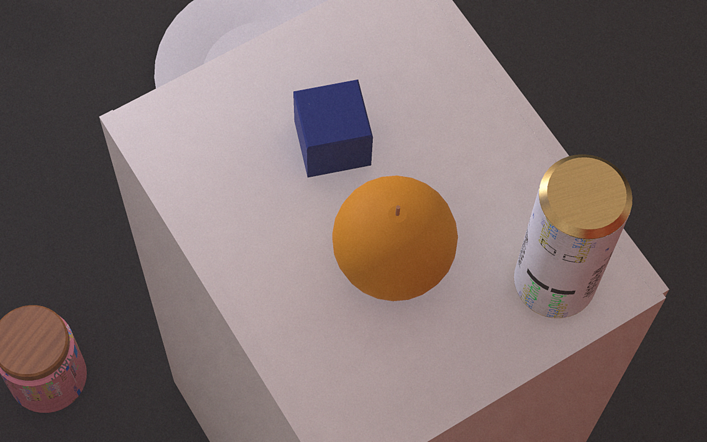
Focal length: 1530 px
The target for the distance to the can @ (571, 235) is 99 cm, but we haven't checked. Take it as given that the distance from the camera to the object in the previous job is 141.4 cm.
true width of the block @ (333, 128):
4.6 cm.
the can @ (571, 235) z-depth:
85.8 cm.
